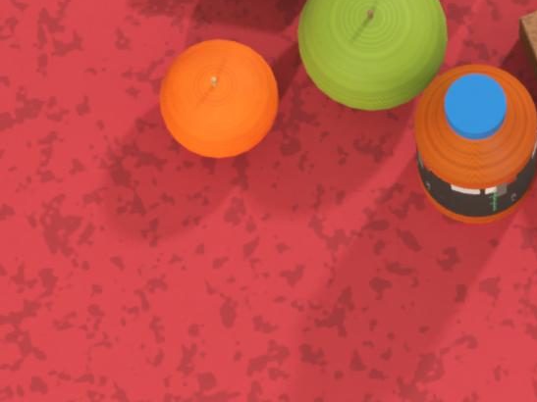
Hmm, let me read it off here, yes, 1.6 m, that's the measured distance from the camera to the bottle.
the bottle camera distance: 1.6 m
